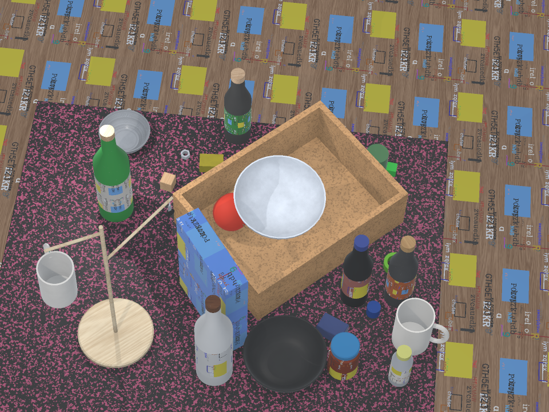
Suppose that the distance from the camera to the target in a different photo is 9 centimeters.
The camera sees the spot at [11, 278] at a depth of 330 centimeters.
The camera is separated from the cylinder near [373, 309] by 325 centimeters.
